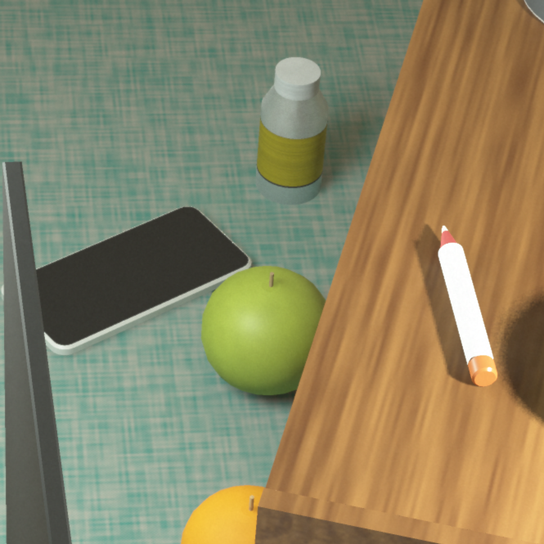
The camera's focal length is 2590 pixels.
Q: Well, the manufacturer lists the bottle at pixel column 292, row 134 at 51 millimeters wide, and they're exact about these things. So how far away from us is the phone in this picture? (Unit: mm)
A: 1913
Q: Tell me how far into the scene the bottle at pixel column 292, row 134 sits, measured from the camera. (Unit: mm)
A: 1963
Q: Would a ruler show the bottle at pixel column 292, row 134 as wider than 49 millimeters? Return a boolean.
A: true
